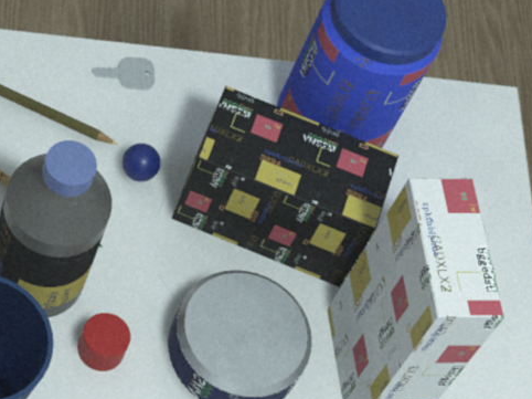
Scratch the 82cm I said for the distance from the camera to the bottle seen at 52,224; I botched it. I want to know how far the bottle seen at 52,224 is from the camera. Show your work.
Real size: about 6.2 cm
Opposite edges: (1, 206), (100, 243)
Size in pixels = sqrt((100 - 1)^2 + (243 - 206)^2) = 106 px
Focal length: about 1890 px
Depth = focal length * real size / size in pixels = 1890 * 6.2 / 106 = 110.5 cm
